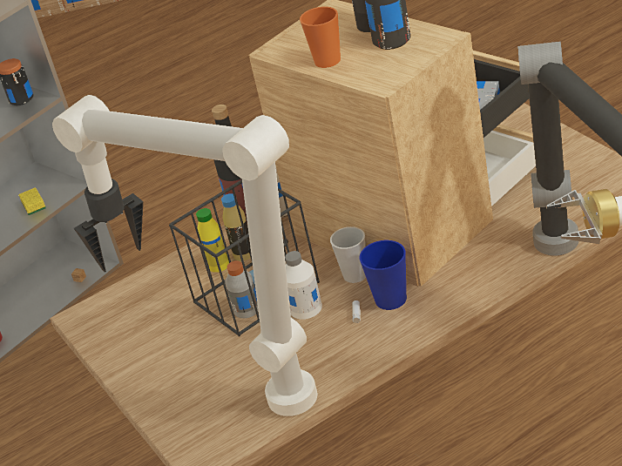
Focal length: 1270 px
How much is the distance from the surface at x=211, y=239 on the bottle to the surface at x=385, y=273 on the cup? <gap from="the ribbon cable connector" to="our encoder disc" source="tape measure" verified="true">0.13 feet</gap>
I get 1.3 feet.
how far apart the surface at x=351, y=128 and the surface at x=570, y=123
Approximately 6.9 feet.
